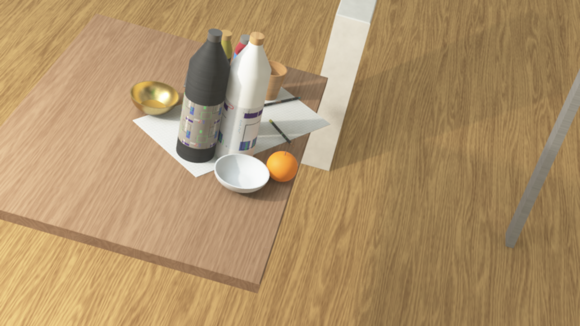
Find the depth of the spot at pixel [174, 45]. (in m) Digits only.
2.44
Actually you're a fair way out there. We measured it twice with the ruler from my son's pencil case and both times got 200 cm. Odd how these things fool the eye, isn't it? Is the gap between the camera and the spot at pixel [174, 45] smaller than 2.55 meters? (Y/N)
Y
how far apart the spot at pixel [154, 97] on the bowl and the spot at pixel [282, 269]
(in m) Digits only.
0.9
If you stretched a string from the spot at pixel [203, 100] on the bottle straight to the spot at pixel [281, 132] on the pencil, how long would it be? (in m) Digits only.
0.25
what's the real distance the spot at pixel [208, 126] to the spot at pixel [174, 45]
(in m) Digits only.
0.42
